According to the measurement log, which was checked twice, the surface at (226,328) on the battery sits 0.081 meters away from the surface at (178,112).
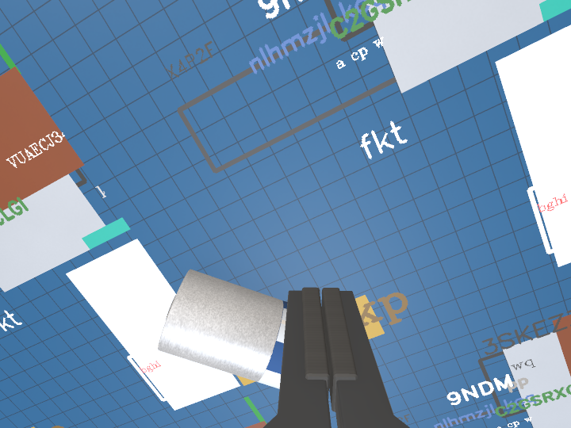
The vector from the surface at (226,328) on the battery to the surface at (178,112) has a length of 0.081 meters.
